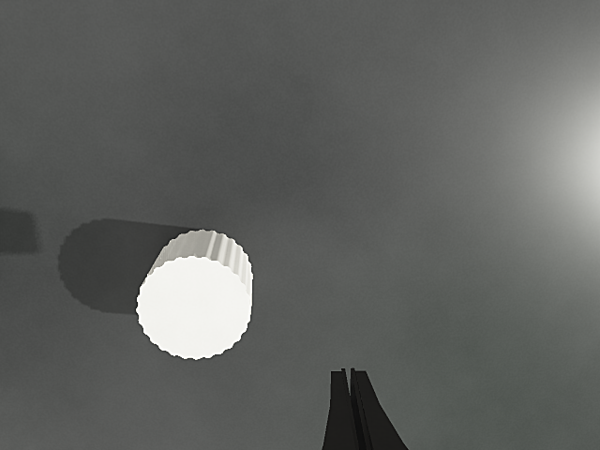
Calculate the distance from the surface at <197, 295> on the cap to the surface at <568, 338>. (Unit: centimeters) 14 centimetres
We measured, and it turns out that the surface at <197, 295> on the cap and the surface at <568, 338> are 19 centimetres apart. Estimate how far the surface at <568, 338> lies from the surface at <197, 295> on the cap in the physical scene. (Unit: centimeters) 19 centimetres
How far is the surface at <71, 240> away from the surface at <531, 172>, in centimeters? 21 centimetres
